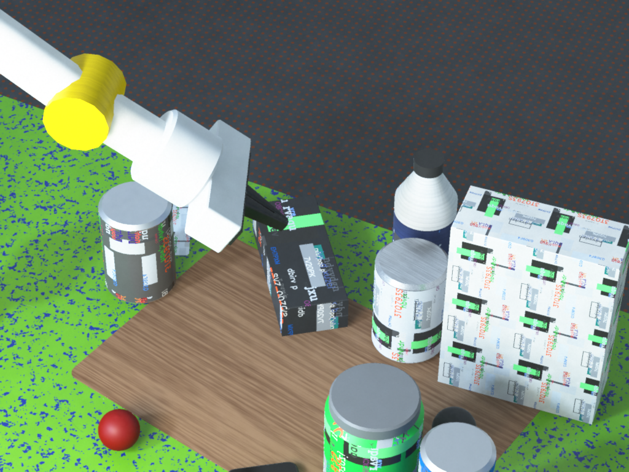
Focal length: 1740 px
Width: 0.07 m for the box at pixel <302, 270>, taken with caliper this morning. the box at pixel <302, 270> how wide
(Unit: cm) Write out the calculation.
Actual span: about 7.0 cm (from the question)
Answer: 7.0 cm
